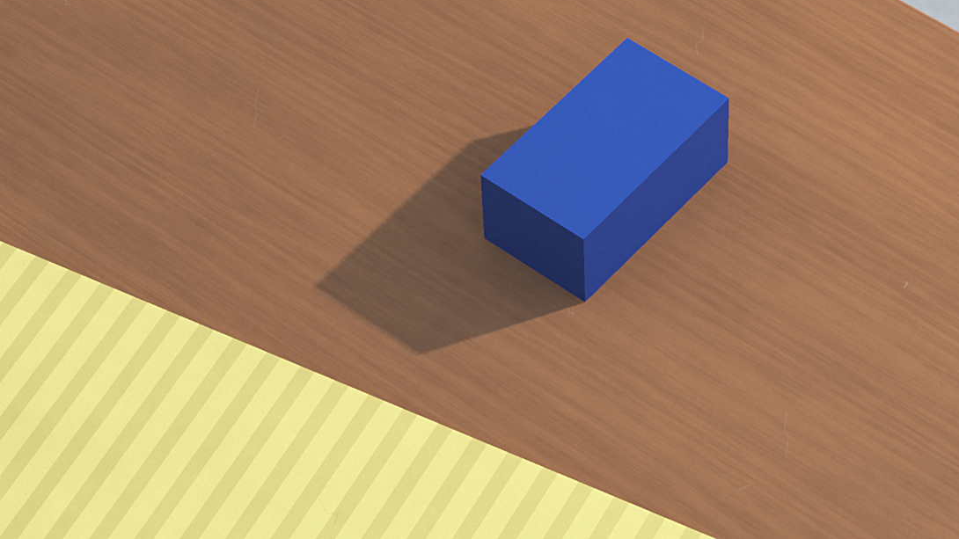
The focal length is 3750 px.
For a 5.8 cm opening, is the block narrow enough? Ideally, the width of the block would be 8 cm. yes
